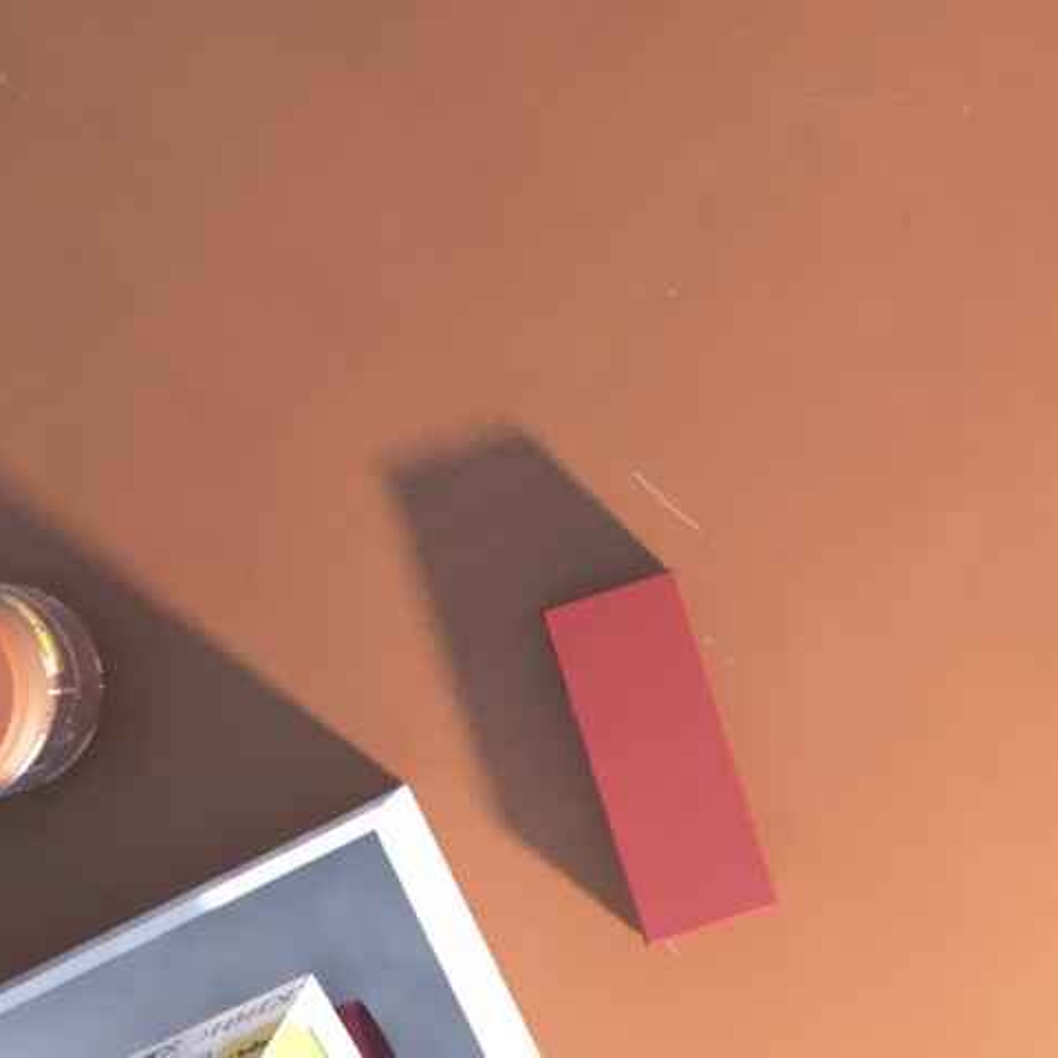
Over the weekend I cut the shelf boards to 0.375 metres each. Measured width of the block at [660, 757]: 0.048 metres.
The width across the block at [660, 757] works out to 0.048 metres.
